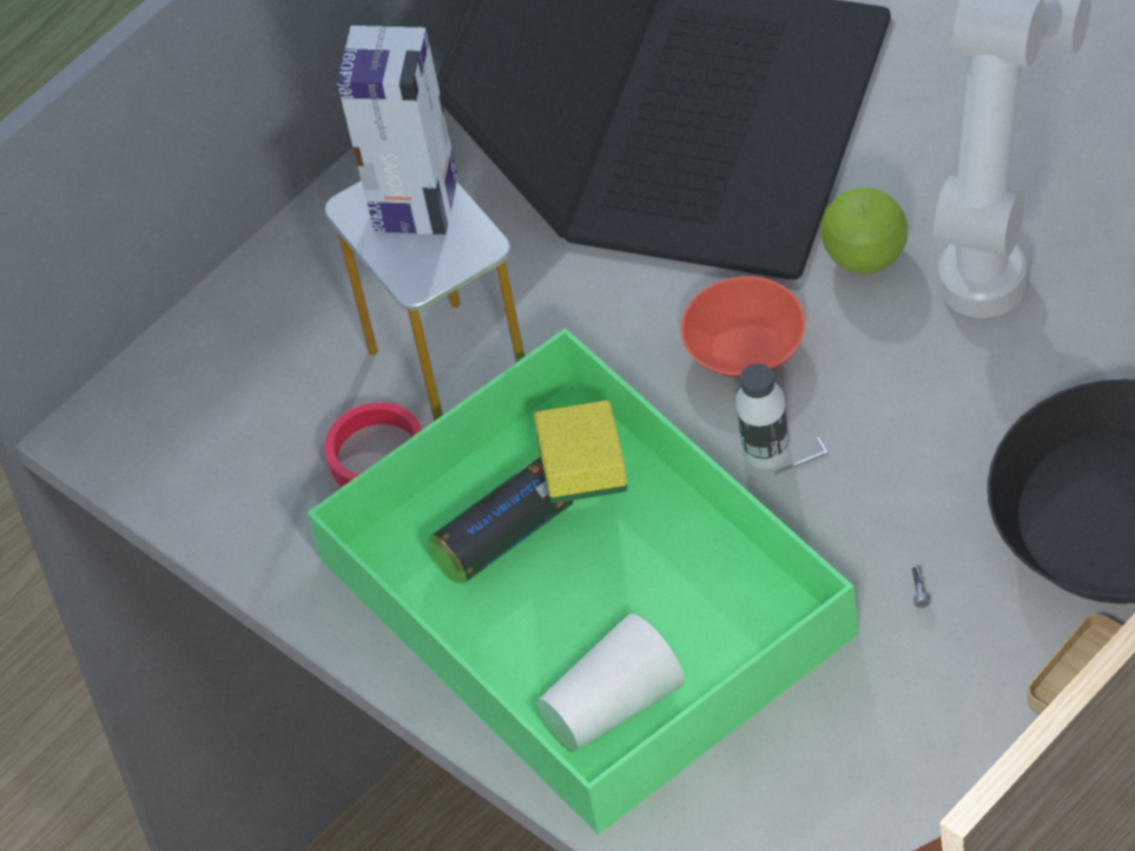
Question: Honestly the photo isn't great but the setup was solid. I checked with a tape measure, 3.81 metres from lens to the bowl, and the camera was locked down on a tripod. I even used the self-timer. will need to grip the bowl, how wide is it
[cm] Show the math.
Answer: Depth = 381.0 cm (as stated)
Endpoints: (681, 338), (803, 312)
Apparent size = √((803 - 681)² + (338 - 312)²) = 125 px
Focal length ≈ 4080 px
Physical size = depth · apparent size / focal length = 381.0 · 125 / 4080 = 11.7 cm
